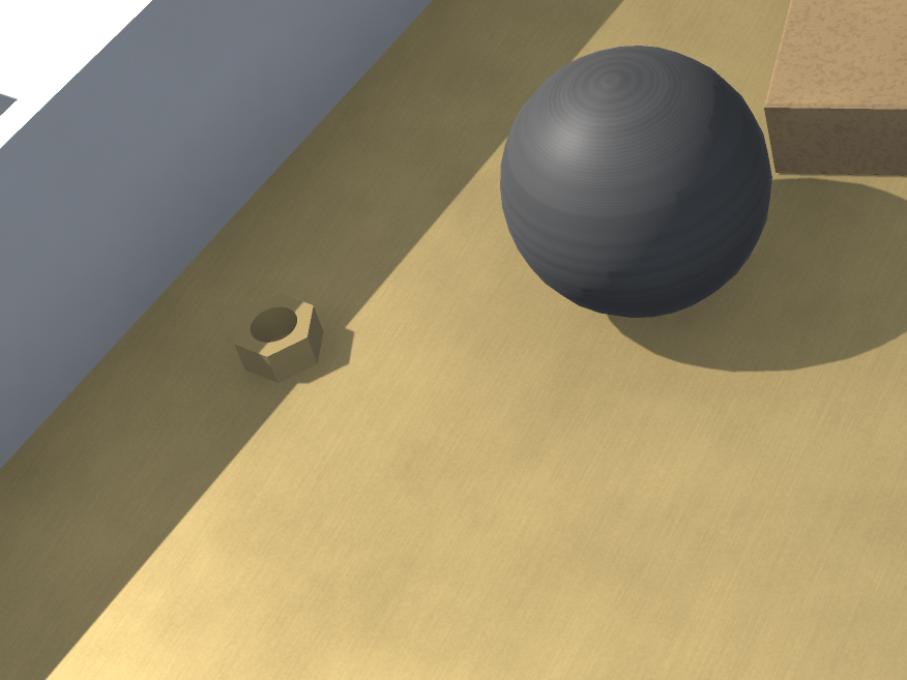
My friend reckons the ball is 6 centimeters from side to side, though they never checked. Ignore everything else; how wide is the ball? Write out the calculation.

Depth ≈ 57.6 cm
Opposite edges: (539, 86), (731, 278)
Size in the image = √((731 - 539)² + (278 - 86)²) = 272 px
Focal length ≈ 2400 px
Physical size = depth · size in the image / focal length = 57.6 · 272 / 2400 = 6.5 cm
